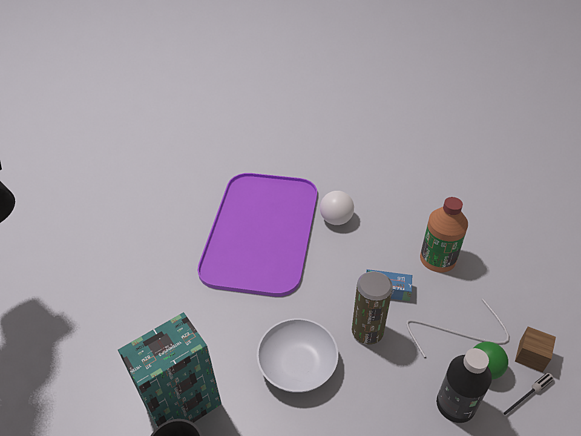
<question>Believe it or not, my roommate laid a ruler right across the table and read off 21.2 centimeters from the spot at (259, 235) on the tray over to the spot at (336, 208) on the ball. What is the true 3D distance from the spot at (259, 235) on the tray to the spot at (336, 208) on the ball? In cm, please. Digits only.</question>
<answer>21.2</answer>
